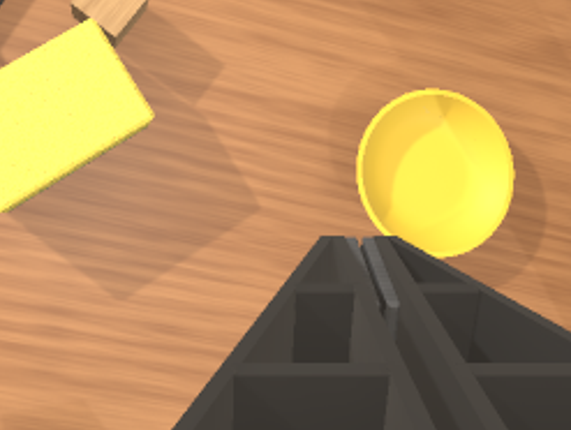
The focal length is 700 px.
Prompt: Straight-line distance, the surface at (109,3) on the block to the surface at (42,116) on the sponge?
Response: approx. 67 millimeters

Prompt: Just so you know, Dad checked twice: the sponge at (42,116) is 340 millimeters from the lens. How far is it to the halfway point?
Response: 170 millimeters

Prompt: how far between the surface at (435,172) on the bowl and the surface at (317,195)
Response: approx. 75 millimeters

